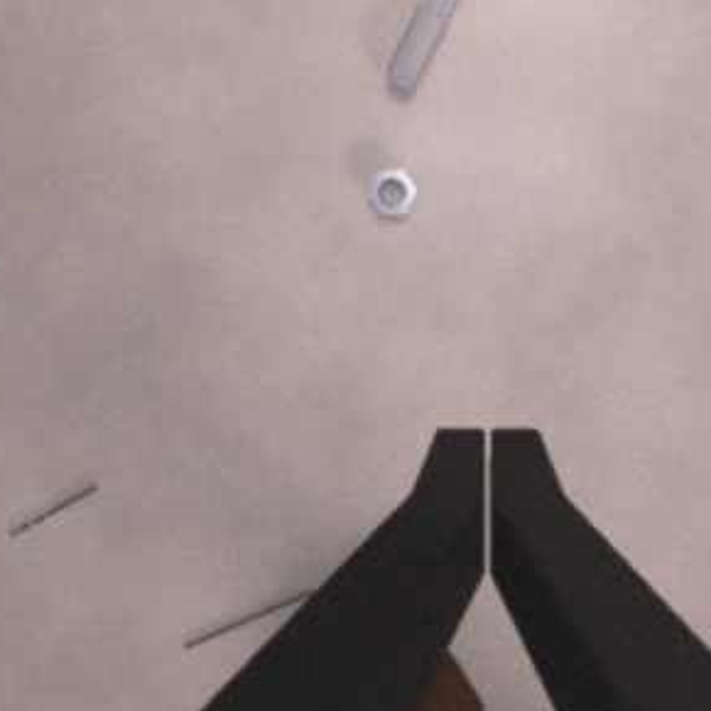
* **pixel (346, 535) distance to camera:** 33.7 centimeters
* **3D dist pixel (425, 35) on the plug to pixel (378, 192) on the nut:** 6.8 centimeters
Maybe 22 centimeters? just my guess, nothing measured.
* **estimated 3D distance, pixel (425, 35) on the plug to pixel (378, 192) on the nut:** 6.8 centimeters
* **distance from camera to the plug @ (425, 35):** 25.6 centimeters
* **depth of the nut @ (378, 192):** 28 centimeters
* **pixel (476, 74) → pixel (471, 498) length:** 23.8 centimeters
